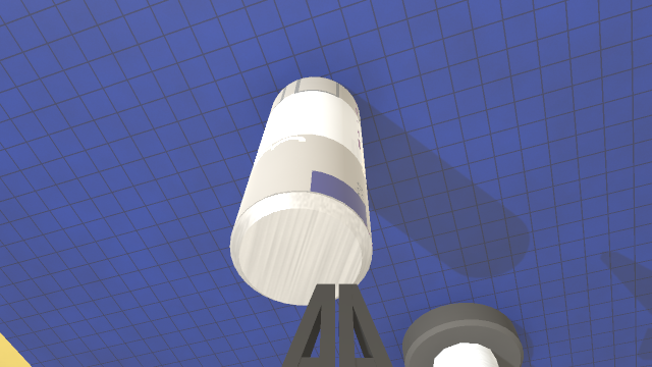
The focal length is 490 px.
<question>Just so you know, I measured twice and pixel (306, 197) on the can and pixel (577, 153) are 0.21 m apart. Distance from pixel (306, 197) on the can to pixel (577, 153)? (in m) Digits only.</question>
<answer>0.21</answer>
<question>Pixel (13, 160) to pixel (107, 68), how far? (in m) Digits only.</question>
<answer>0.095</answer>
